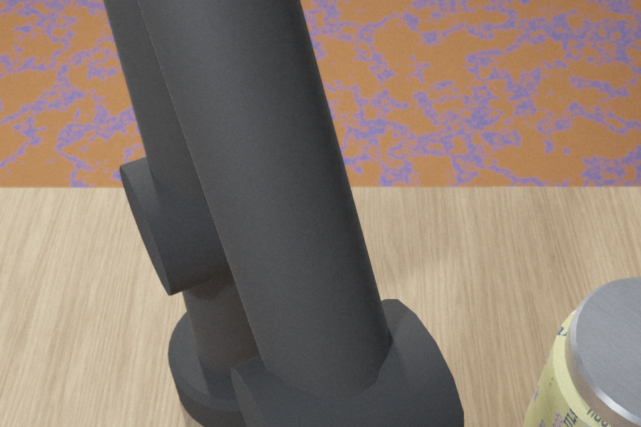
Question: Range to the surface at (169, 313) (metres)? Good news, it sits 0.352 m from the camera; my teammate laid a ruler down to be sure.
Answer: 0.352 m

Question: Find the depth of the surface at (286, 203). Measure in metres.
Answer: about 0.169 m

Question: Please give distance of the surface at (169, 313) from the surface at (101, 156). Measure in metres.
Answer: about 1.09 m

